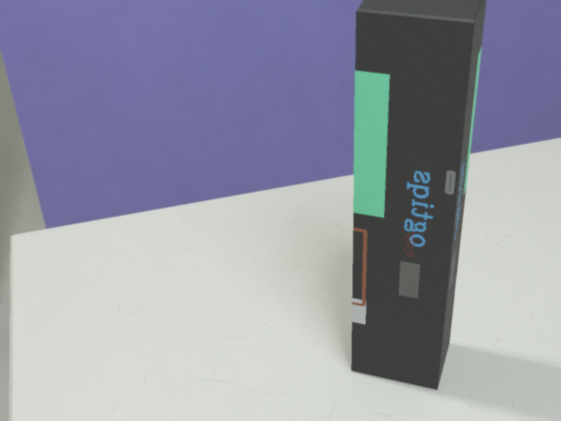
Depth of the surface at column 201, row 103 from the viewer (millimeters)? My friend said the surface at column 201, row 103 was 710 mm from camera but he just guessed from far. Approximately 835 mm.
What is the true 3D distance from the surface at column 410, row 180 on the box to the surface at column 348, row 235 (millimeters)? I get 169 mm.
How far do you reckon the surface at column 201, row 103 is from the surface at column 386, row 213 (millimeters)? About 502 mm, straight-line.
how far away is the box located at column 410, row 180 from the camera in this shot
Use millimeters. 346 mm from the camera.
